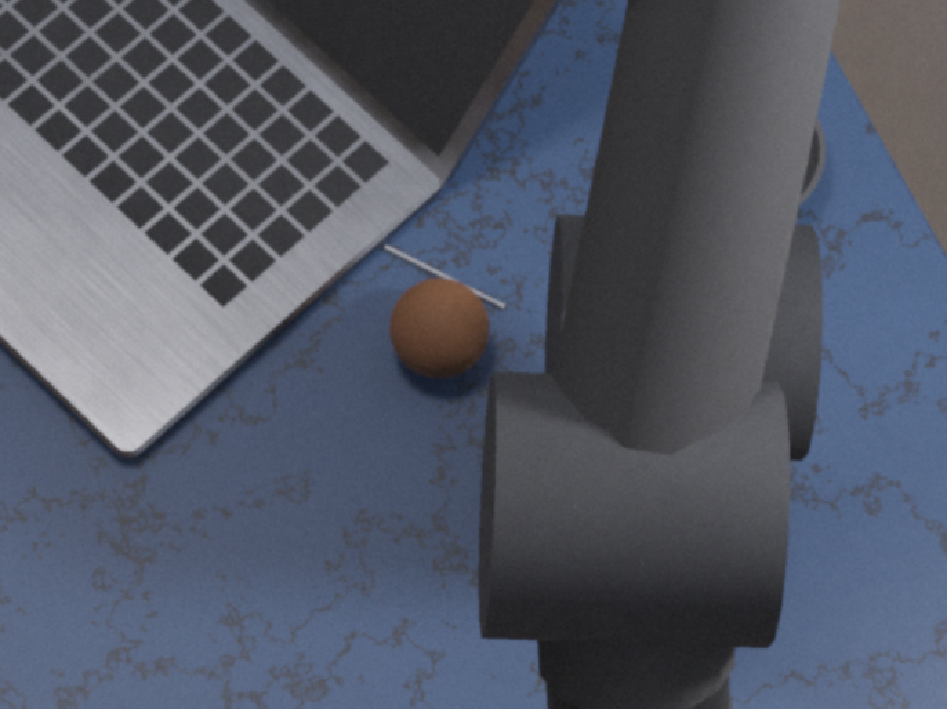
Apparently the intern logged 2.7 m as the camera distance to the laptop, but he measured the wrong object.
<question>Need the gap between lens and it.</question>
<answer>Seen from the camera, the laptop lies at a depth of 2.12 m.</answer>
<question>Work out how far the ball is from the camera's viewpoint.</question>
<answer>The distance between the lens and the ball is 2.02 m.</answer>
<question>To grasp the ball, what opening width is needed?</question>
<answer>Edge to edge, the ball spans 0.05 m.</answer>
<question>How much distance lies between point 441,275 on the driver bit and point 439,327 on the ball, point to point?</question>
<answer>The Euclidean distance from point 441,275 on the driver bit to point 439,327 on the ball measures 0.06 m.</answer>
